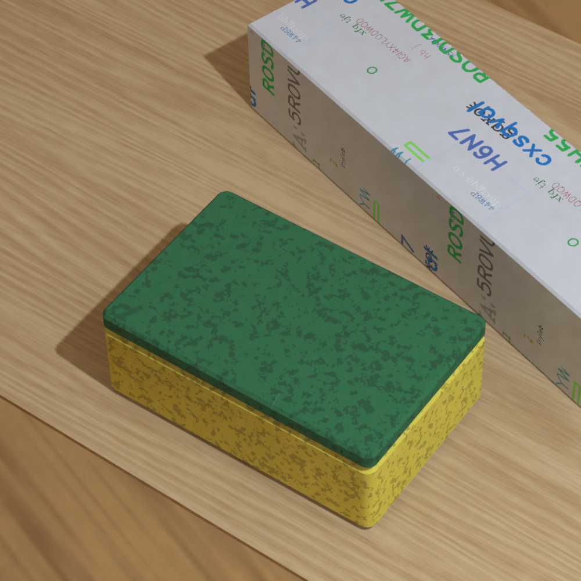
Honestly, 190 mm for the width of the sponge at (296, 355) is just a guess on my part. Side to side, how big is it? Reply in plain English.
The true width of the sponge at (296, 355) is 69 mm.

